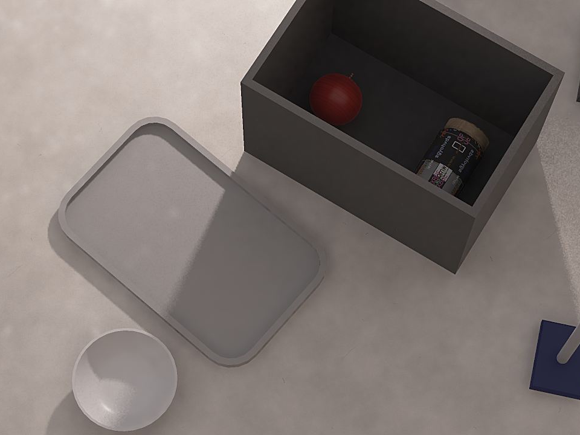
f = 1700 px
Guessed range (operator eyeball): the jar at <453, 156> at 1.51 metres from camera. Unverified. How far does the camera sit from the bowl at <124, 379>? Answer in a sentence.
I'd say 1.99 metres.
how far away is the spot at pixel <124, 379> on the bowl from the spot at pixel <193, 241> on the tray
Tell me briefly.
About 0.19 metres apart.
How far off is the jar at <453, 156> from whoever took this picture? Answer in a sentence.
The camera is 2.02 metres from the jar at <453, 156>.
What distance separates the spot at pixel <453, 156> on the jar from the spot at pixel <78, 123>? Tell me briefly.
Straight line: 0.46 metres.
